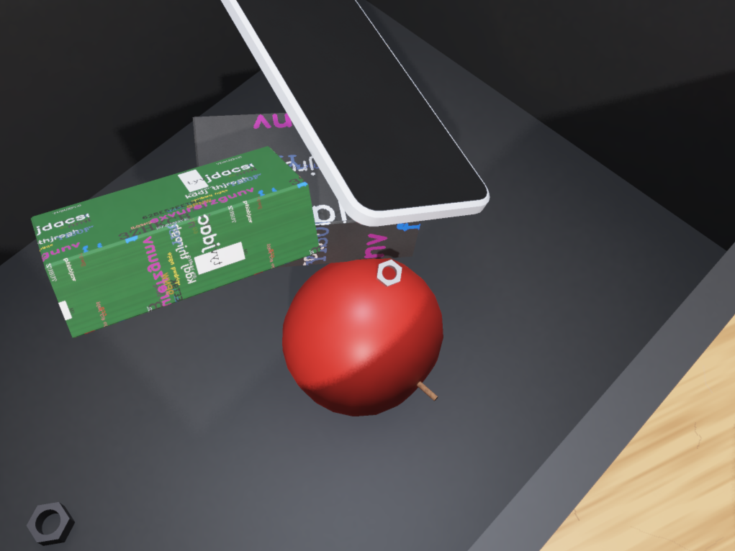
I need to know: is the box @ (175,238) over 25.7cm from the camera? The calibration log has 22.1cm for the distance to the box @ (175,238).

No

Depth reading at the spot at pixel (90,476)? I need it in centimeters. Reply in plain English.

30.3cm from the camera.

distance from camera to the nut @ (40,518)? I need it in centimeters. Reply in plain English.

The depth is 29.2cm.

